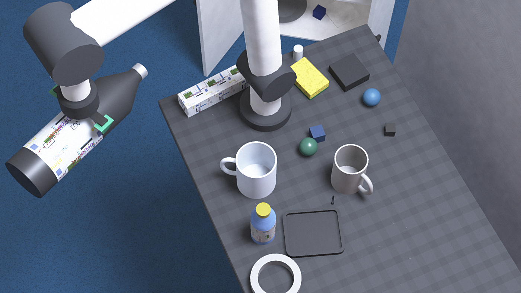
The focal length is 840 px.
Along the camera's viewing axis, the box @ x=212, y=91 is 6.3 ft out.
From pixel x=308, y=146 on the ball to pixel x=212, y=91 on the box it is 0.9 ft.
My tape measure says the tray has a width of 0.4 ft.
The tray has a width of 0.4 ft.
